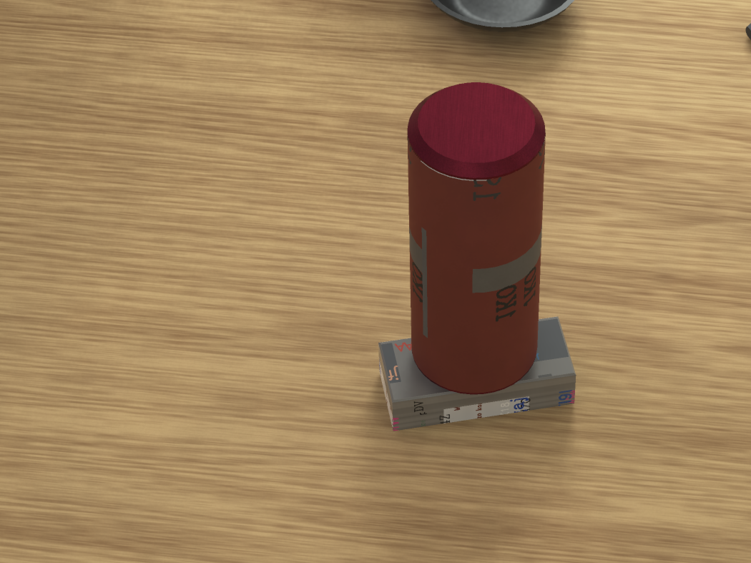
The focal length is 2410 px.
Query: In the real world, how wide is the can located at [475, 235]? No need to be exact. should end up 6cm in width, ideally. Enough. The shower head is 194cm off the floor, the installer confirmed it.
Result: It measures about 5cm.
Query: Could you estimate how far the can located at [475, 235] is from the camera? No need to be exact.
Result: Roughly 93cm.
